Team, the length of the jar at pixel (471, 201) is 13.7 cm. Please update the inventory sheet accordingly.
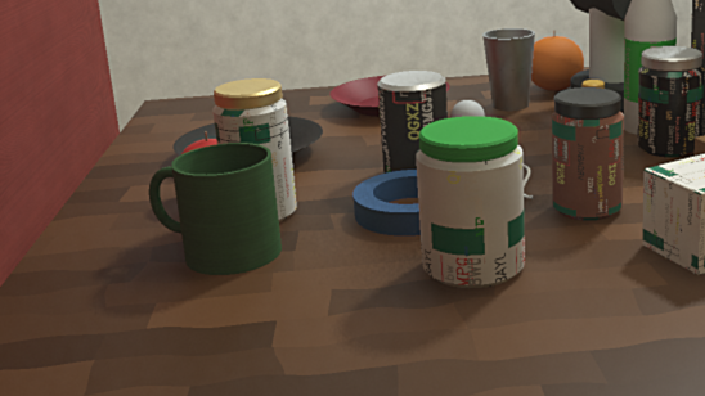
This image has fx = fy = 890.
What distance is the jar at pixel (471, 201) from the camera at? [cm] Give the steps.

Real size = 13.7 cm, as given
Edge pixels: (466, 117), (476, 287)
Size in pixels = √((476 − 466)² + (287 − 117)²) = 170 px
Distance from the camera = focal length × real size ÷ size in pixels = 890 × 13.7 ÷ 170 = 71.7 cm
